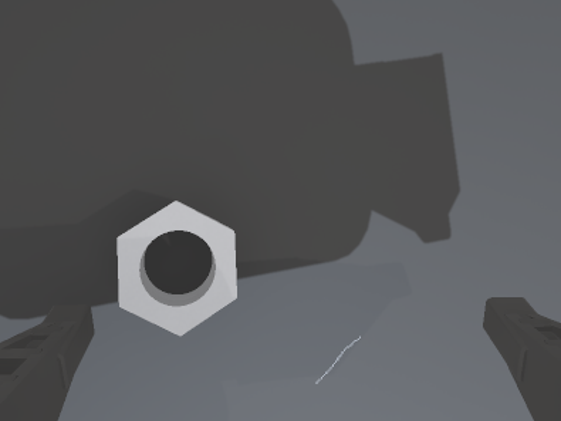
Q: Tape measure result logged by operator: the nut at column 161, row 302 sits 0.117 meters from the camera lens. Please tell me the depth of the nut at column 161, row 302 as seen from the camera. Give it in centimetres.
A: The distance between the lens and the nut at column 161, row 302 is 11.7 cm.
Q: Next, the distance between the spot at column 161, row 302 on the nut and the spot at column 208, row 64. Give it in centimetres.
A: Going straight from the spot at column 161, row 302 on the nut to the spot at column 208, row 64 covers 5.9 cm.
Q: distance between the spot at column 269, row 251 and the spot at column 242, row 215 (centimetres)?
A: The spot at column 269, row 251 and the spot at column 242, row 215 are 1.1 cm apart.
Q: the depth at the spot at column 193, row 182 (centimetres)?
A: The spot at column 193, row 182 is at a depth of 13 cm.
